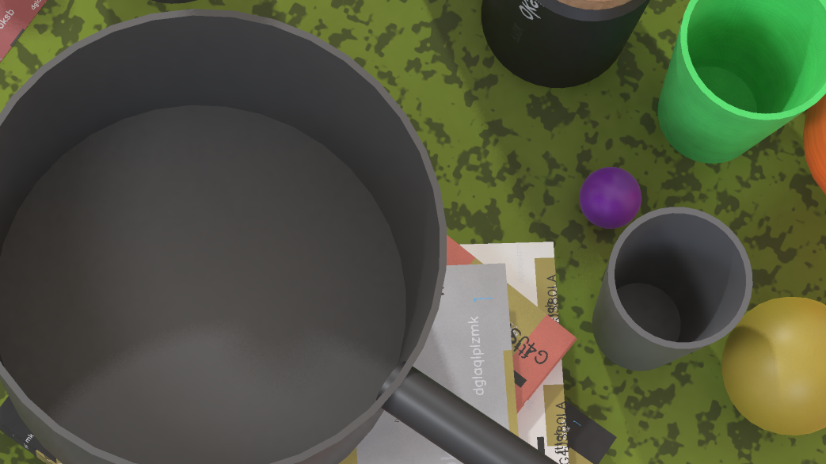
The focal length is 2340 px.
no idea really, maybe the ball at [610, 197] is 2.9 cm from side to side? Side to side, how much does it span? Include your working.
Depth ≈ 114.6 cm
Opposite edges: (579, 197), (641, 197)
Size in the image = 641 - 579 = 62 px
Physical size = depth × size in the image / focal length = 114.6 × 62 / 2340 = 3.0 cm
